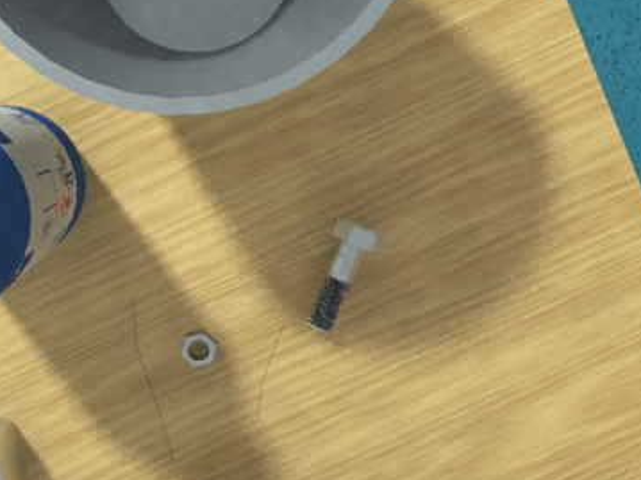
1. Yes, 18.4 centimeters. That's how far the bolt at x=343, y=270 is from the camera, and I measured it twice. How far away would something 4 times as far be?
73.6 centimeters
